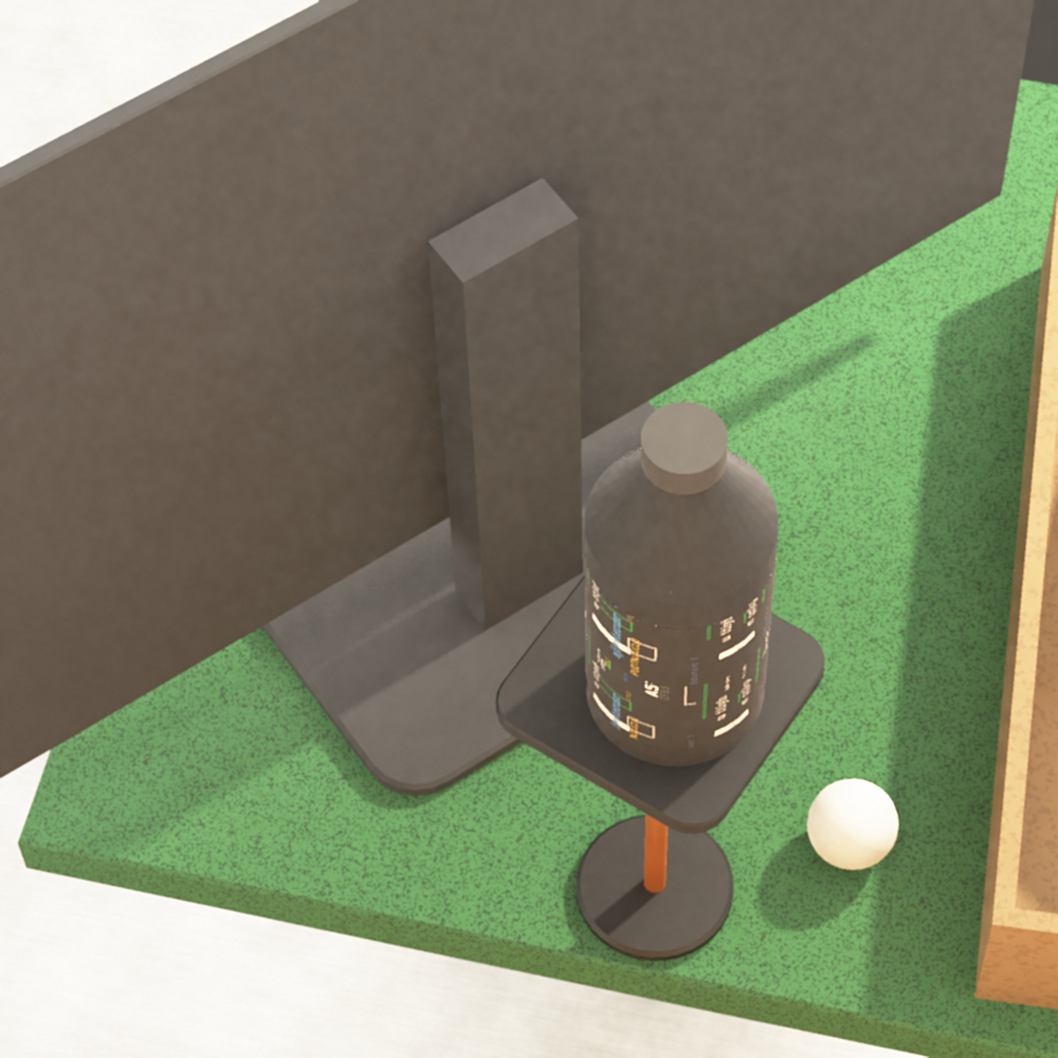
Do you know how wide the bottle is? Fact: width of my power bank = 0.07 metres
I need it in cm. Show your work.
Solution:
Distance from the camera ≈ 114.1 cm
Opposite edges: (585, 584), (772, 584)
Size in the image = 772 - 585 = 187 px
Focal length ≈ 3150 px
True size = distance from the camera · size in the image / focal length = 114.1 · 187 / 3150 = 6.8 cm
